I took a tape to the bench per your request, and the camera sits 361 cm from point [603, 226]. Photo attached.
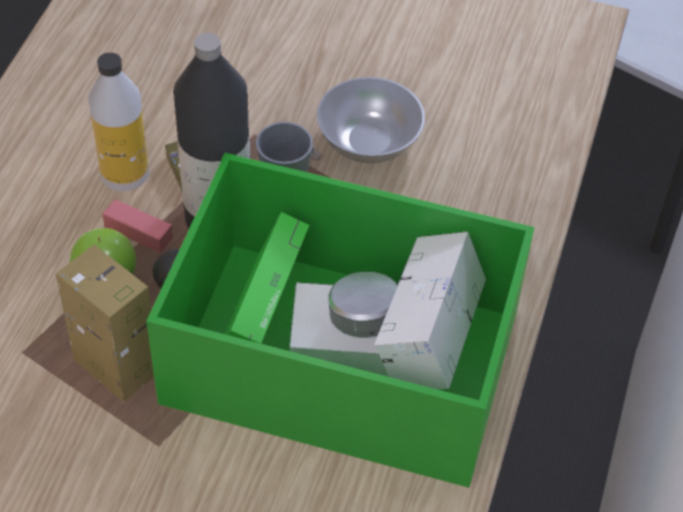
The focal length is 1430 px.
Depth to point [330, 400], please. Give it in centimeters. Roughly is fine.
190
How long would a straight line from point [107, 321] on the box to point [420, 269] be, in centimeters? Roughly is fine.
44
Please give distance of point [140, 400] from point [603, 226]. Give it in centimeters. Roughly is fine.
185
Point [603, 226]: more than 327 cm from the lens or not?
Yep.
